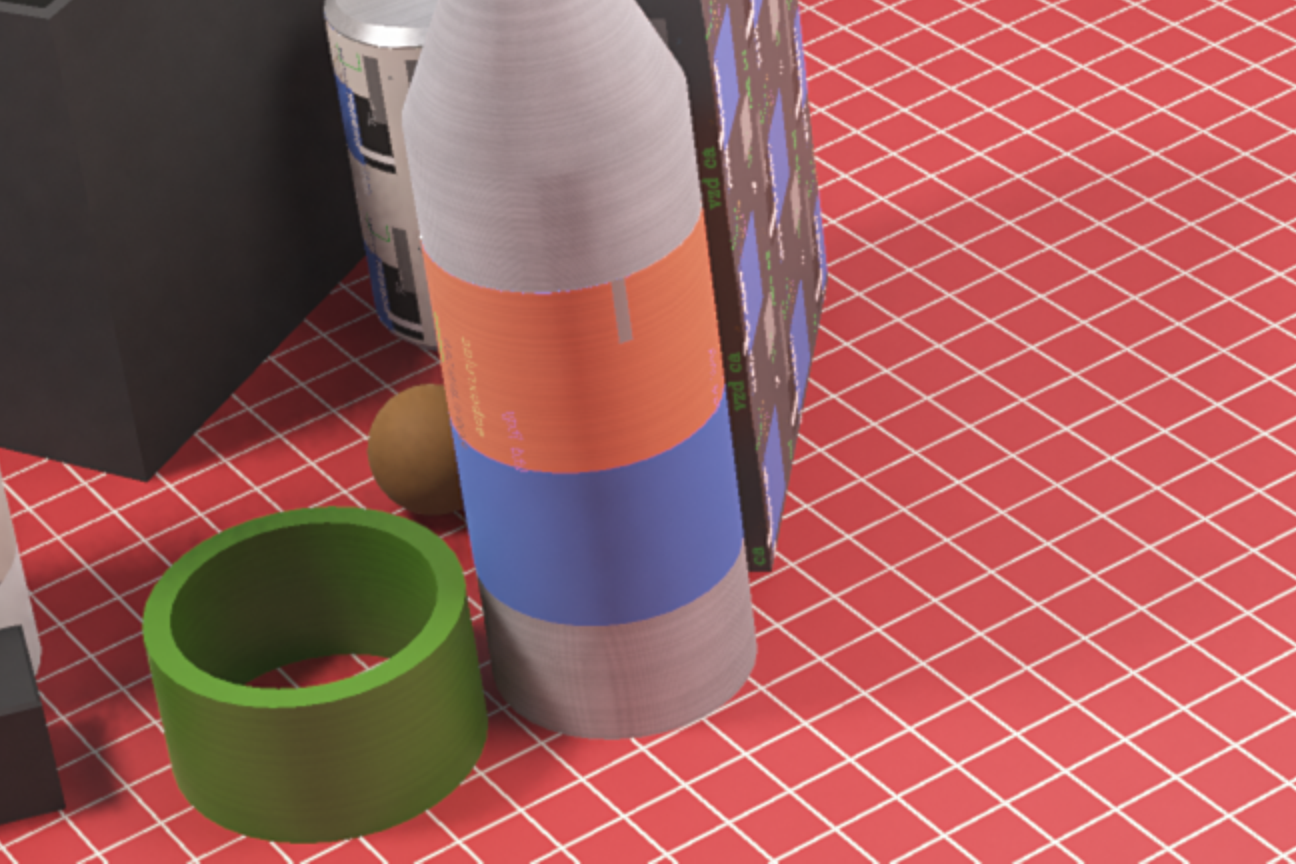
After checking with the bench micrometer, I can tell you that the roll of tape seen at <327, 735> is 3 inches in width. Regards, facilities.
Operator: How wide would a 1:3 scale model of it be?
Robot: 1 inch.
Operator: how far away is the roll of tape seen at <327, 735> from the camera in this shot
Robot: 37 inches.
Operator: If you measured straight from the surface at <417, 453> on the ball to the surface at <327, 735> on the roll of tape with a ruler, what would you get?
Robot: 5 inches.
